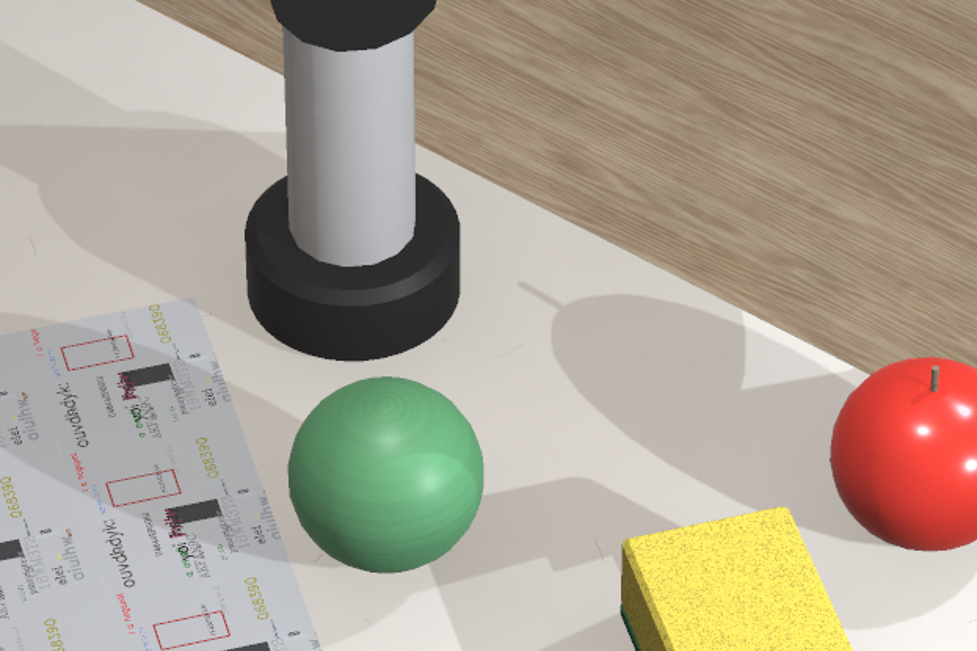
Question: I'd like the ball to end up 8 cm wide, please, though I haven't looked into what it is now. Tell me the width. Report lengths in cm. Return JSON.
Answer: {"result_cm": 7}

